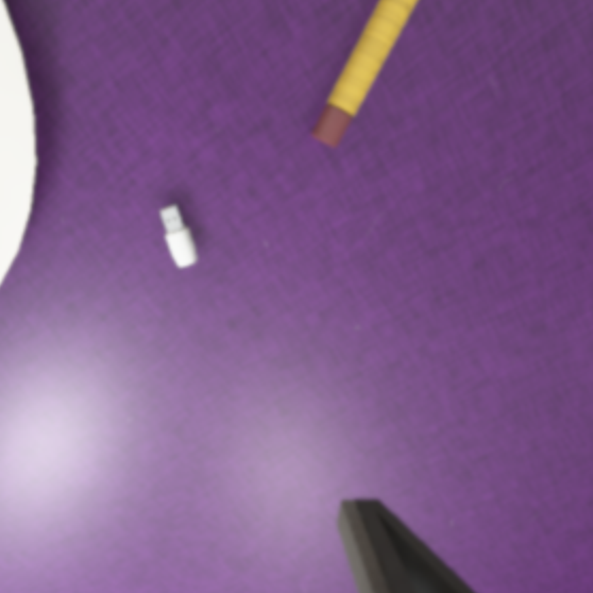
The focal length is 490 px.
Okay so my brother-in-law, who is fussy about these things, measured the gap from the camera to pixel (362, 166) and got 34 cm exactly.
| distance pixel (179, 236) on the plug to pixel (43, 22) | 14.1 cm |
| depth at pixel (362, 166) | 34 cm |
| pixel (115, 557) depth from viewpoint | 41 cm |
